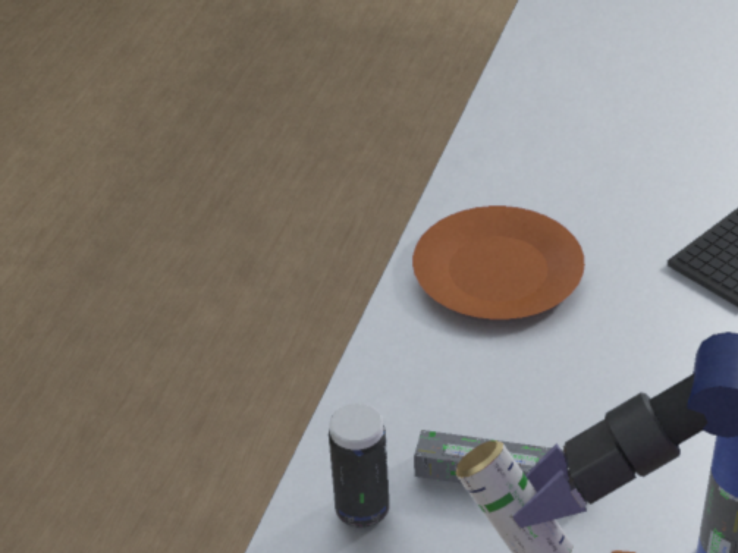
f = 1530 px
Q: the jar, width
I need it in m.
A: 0.06 metres.
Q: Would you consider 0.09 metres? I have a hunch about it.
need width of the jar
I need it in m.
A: 0.06 metres.
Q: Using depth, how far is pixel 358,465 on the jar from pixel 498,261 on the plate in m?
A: 0.51 metres.
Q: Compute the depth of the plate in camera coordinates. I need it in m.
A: 2.1 metres.
